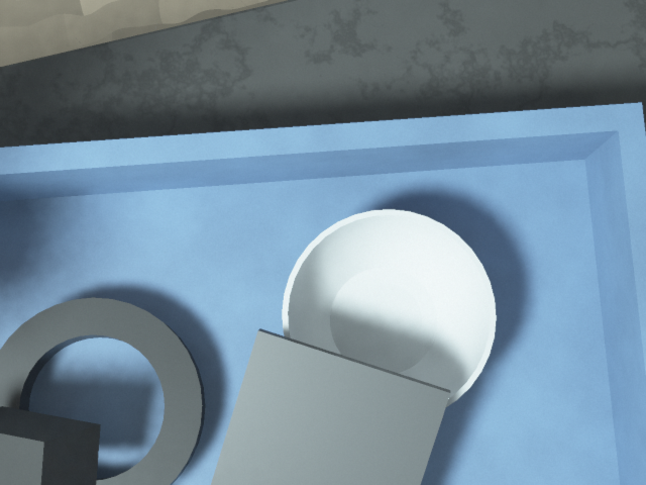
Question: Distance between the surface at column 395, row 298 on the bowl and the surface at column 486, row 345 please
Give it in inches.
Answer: They're about 2.6 inches apart.

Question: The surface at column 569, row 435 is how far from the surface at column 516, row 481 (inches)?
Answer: The distance is about 1.5 inches.

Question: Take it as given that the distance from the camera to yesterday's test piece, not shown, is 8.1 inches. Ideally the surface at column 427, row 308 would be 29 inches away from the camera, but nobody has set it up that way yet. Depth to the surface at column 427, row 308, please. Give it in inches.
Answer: 26.7 inches or so.

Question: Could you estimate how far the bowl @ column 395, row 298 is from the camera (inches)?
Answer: It's 26.7 inches away.

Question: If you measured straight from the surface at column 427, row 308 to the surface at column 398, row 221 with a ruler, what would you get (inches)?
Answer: Around 2.2 inches.

